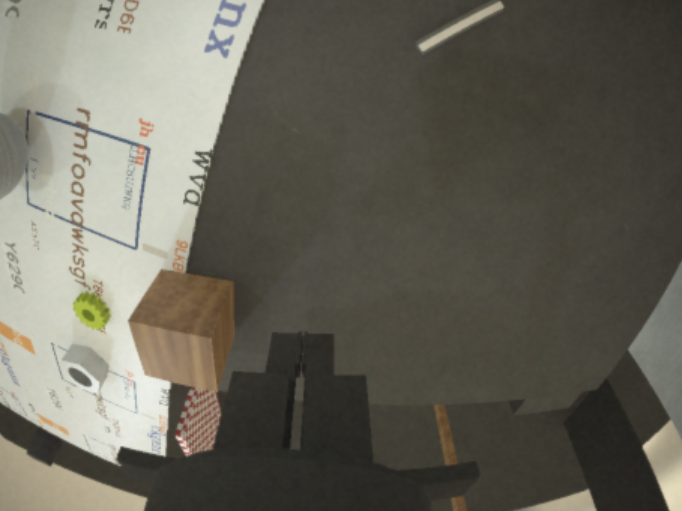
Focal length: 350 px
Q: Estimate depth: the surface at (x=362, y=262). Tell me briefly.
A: The depth of the surface at (x=362, y=262) is 16 centimetres.
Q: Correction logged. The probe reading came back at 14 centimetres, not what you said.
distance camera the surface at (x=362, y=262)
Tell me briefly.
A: Seen from the camera, the surface at (x=362, y=262) lies at a depth of 14 centimetres.
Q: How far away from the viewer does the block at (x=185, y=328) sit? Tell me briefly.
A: The camera is separated from the block at (x=185, y=328) by 11 centimetres.
